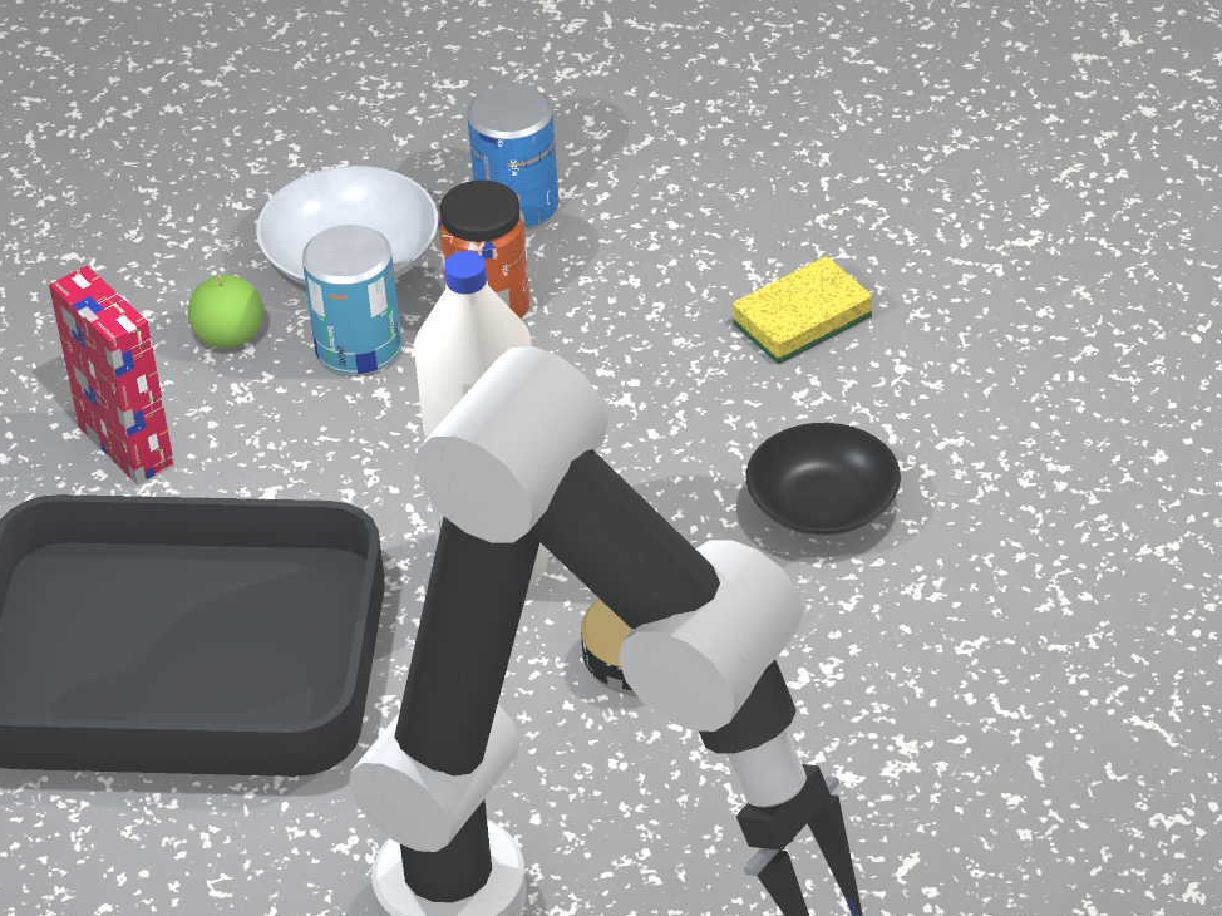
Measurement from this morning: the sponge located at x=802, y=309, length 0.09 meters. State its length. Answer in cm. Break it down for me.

Real span ≈ 9.0 cm (your figure)
No estimate is needed, so the answer is 9.0 cm.
